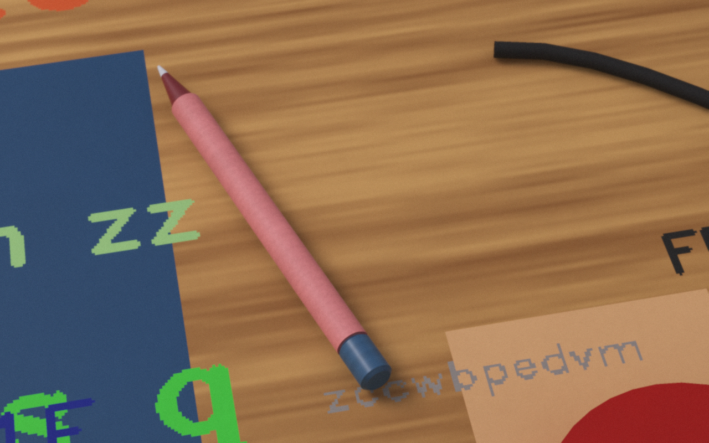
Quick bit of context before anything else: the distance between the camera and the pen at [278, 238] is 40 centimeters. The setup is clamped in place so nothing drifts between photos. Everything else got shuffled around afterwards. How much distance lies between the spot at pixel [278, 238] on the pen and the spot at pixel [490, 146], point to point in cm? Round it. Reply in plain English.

Straight line: 7 centimeters.

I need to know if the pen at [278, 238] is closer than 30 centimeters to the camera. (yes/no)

No

